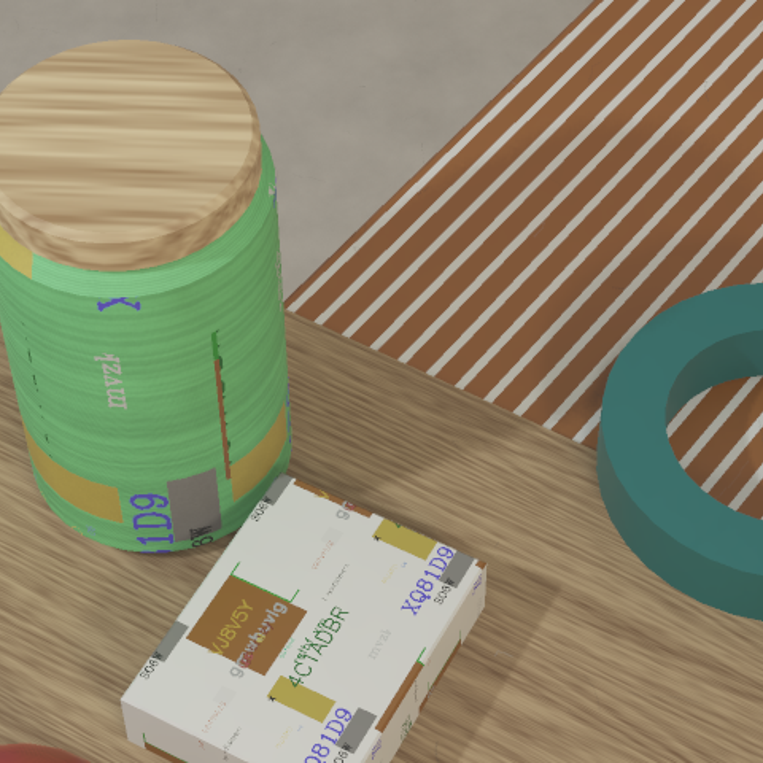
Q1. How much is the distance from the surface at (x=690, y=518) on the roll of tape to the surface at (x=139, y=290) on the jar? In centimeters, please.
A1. 18.8

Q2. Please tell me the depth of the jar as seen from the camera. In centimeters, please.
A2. 59.8

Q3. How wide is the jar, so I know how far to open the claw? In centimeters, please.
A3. 8

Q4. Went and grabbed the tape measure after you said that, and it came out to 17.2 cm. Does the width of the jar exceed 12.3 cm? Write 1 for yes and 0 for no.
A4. 1

